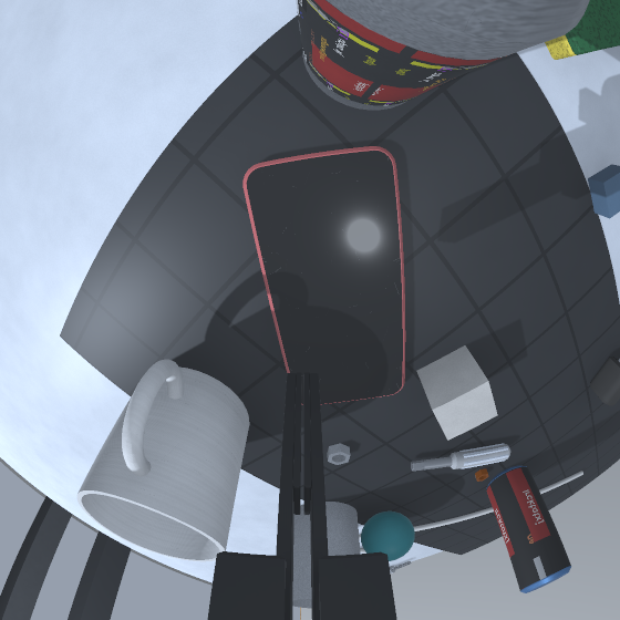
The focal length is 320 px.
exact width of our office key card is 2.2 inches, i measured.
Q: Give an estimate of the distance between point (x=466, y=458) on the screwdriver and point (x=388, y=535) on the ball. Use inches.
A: 4.3 inches
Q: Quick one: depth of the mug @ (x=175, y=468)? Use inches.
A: 5.1 inches
